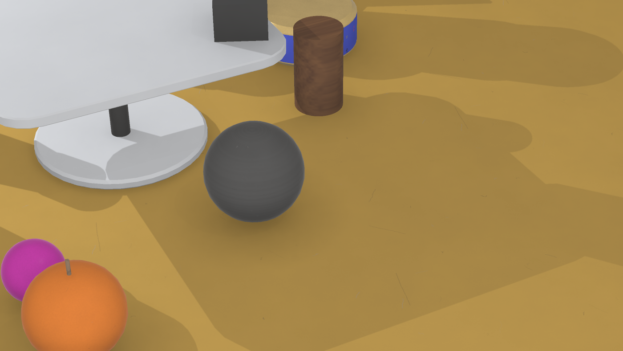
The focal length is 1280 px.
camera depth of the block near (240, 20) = 85 cm
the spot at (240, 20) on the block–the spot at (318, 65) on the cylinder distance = 10 cm
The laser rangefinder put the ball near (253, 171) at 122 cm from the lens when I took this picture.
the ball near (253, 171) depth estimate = 122 cm
